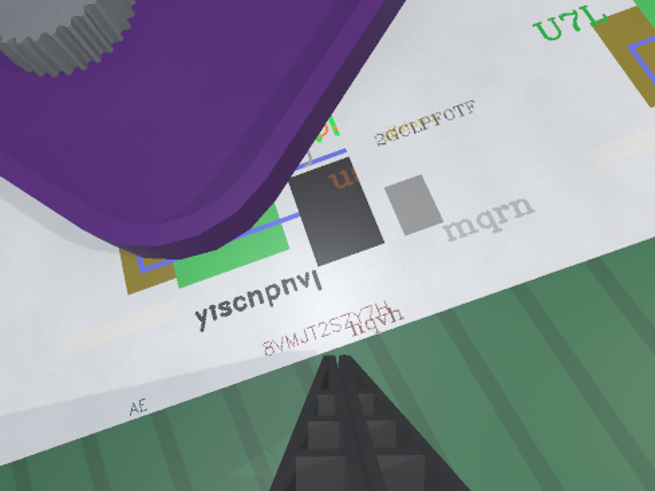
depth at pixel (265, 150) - 13 cm
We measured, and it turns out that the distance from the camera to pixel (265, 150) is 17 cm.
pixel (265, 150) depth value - 17 cm
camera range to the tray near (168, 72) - 21 cm
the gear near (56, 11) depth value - 19 cm
